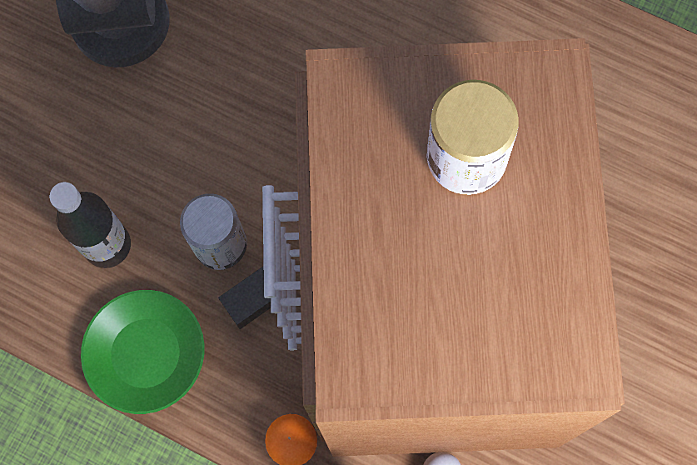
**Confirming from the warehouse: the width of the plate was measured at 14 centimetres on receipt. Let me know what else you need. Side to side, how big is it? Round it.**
14 centimetres

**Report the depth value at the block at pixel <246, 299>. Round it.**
Roughly 149 centimetres

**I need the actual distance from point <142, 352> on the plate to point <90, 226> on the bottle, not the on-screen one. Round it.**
Roughly 19 centimetres

